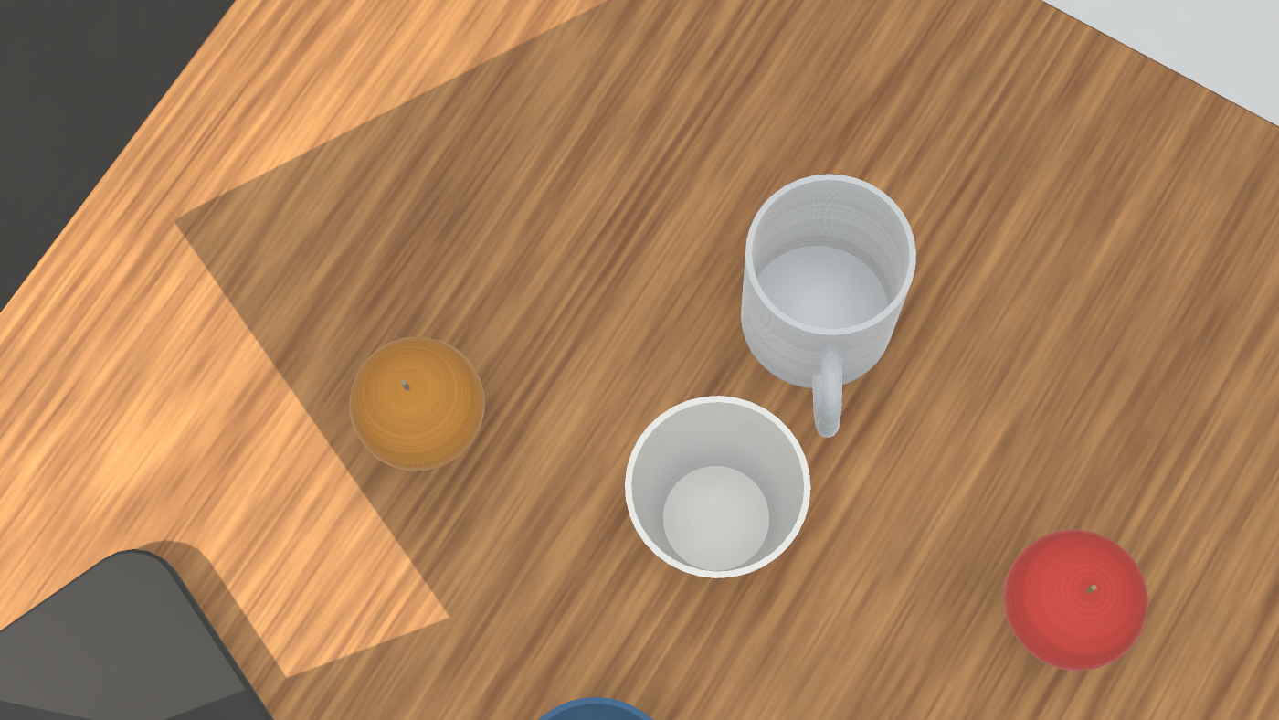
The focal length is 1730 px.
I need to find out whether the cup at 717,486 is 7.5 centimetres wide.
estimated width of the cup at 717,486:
8.4 centimetres
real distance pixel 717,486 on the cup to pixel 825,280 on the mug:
12.2 centimetres
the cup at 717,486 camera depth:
87 centimetres
